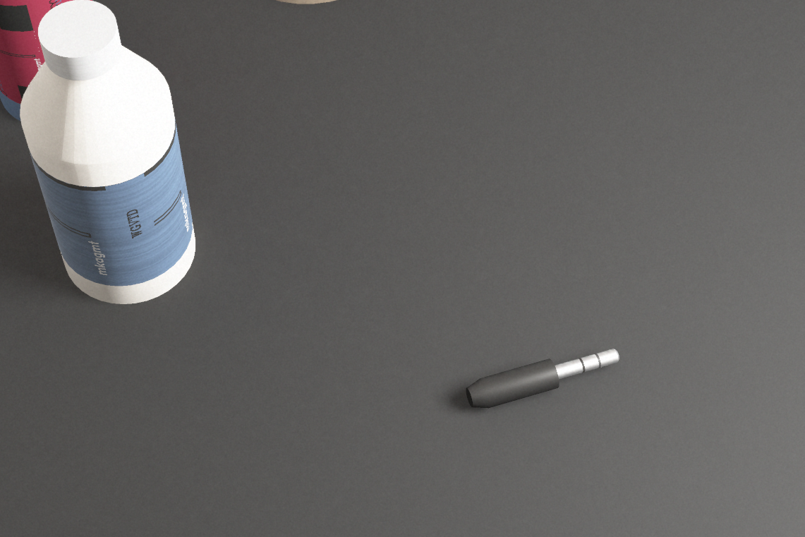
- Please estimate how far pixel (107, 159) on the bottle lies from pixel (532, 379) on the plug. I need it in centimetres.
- approx 20.2 centimetres
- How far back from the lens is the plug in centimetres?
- 62.3 centimetres or so.
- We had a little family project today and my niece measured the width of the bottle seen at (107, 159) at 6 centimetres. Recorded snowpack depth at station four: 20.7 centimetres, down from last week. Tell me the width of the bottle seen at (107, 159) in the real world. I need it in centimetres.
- 6 centimetres, going by the figure you gave.
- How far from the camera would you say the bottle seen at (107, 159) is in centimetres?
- Depth: 57.9 centimetres.
